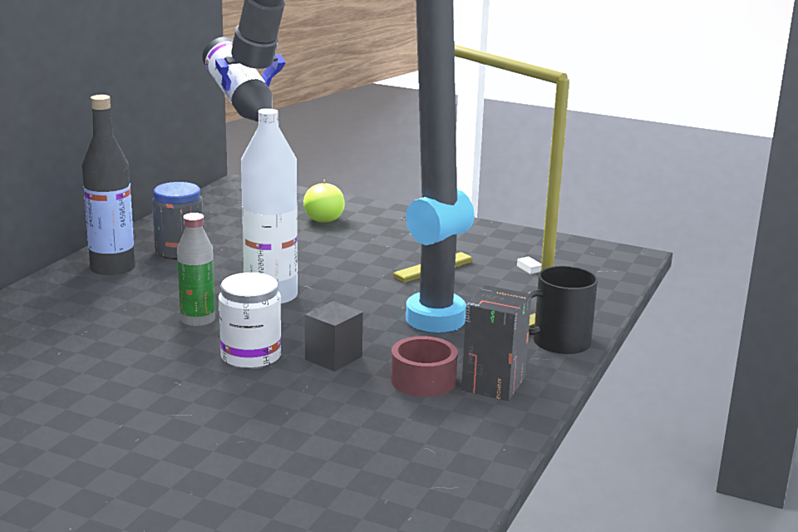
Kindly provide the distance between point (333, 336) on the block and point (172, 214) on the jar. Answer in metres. 0.5 meters
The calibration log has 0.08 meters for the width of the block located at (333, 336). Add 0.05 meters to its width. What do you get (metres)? 0.13 meters
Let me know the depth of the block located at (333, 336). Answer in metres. 1.58 meters
